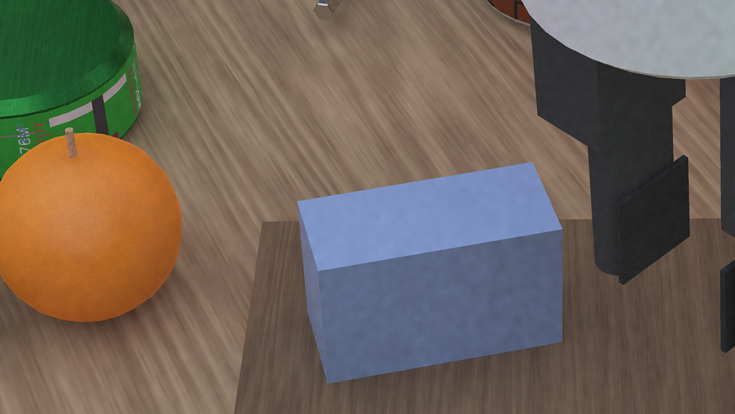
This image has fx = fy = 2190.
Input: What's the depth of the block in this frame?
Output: Around 0.655 m
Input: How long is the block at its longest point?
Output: Around 0.082 m
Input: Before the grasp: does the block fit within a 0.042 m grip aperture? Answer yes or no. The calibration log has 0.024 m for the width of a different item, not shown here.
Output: No
